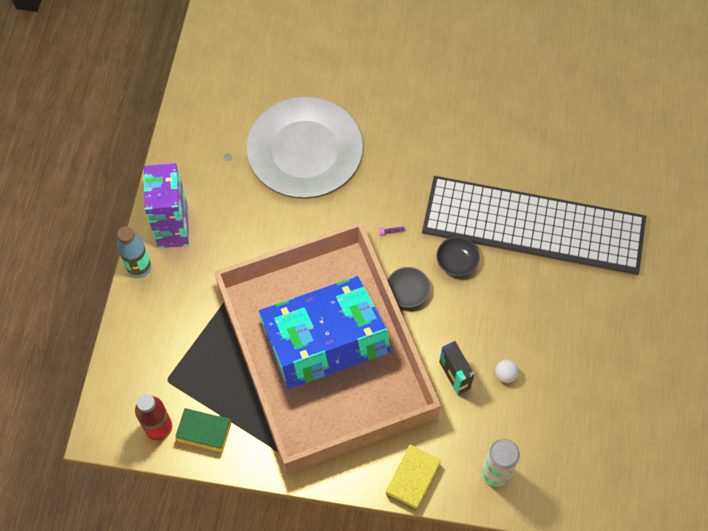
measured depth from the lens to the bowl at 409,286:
7 feet
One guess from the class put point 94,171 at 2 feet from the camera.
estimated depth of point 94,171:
11 feet
